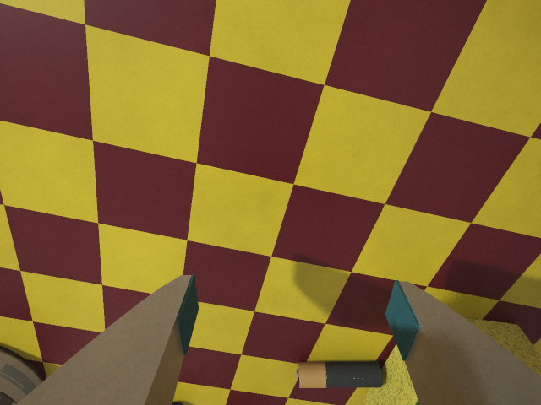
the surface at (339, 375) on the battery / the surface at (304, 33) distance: 18.4 centimetres.
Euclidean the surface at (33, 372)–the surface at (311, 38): 25.7 centimetres.
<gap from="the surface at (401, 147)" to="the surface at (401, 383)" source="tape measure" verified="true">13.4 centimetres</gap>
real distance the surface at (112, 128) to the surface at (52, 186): 4.2 centimetres.
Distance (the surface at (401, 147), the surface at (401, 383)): 13.4 centimetres.
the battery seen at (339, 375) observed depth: 19 centimetres.
